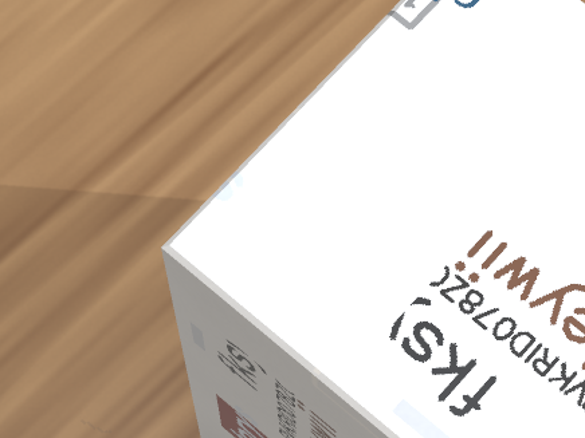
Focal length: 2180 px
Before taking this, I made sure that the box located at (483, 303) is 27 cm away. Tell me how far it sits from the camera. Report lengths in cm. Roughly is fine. 27 cm
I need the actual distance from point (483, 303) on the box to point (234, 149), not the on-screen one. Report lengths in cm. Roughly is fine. 14 cm
